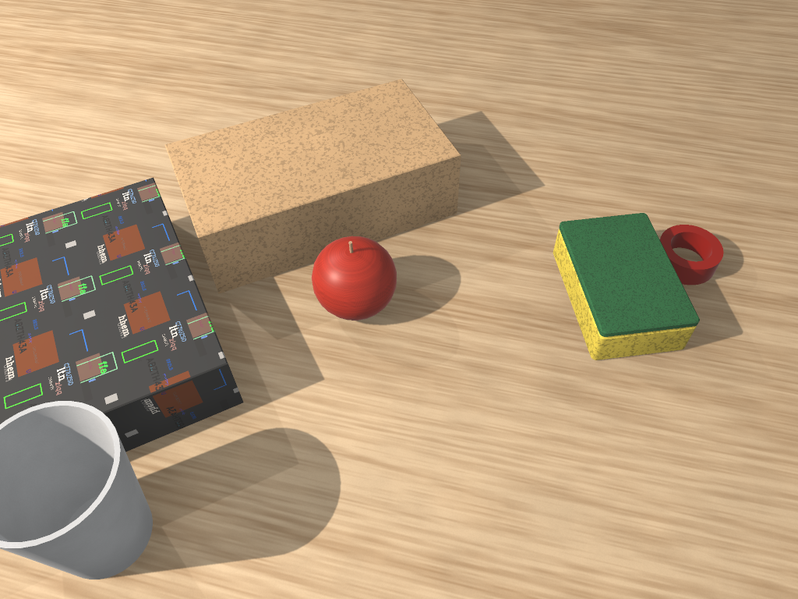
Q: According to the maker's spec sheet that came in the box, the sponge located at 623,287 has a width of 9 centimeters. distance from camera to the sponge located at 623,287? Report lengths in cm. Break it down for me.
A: Real size: about 9.0 cm (from the question)
Opposite edges: (571, 304), (673, 266)
Apparent size = sqrt((673 - 571)^2 + (304 - 266)^2) = 109 px
Focal length: about 670 px
Distance from the camera = focal length * real size / apparent size = 670 * 9.0 / 109 = 55.3 cm
